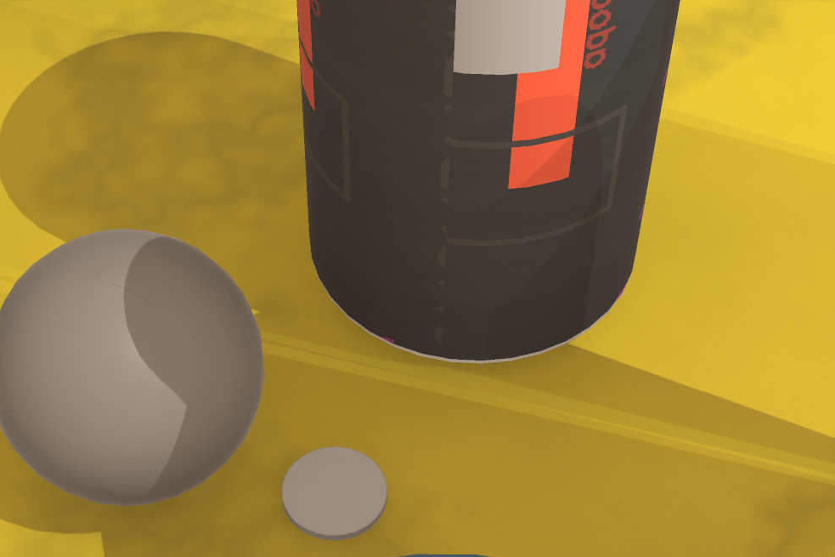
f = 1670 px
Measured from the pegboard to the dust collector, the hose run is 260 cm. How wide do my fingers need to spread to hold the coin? 1.9 cm.
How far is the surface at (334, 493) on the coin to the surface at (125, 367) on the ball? 5.3 cm.
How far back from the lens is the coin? 30.5 cm.
